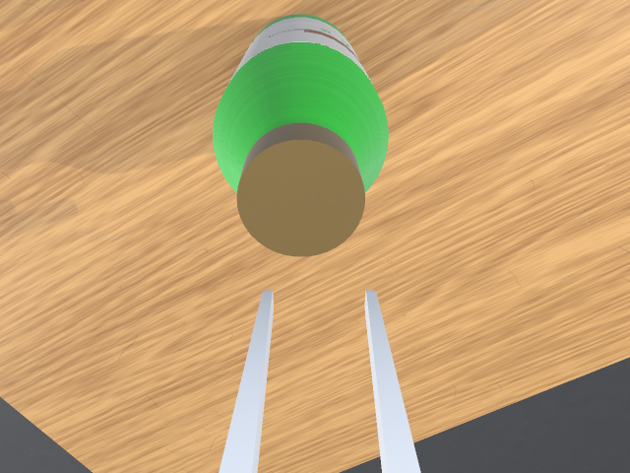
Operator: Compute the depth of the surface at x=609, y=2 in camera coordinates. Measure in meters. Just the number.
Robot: 0.235
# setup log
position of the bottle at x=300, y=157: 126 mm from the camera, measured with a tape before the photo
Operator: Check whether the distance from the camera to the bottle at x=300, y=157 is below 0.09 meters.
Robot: no
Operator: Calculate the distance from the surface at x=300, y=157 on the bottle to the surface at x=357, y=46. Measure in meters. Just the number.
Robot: 0.161
